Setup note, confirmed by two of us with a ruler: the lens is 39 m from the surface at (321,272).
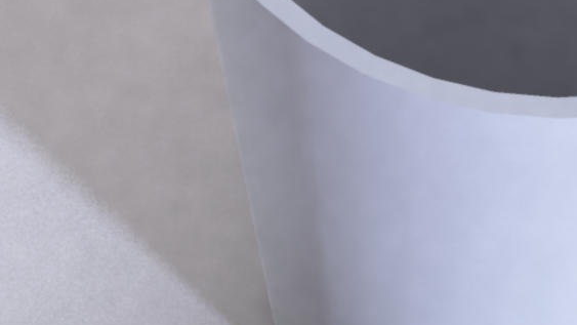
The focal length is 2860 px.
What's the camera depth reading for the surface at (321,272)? 39 m can't be right. It looks like about 39cm.
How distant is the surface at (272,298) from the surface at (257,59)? 8cm
